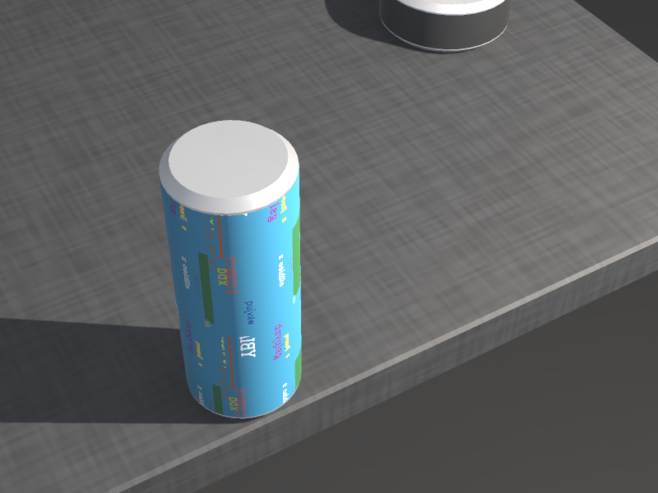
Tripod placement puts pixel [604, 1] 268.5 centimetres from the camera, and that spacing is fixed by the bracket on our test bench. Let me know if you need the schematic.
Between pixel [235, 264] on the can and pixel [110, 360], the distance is 14.3 centimetres.
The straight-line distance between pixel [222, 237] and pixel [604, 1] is 242.9 centimetres.
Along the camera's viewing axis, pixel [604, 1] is 268.5 centimetres out.
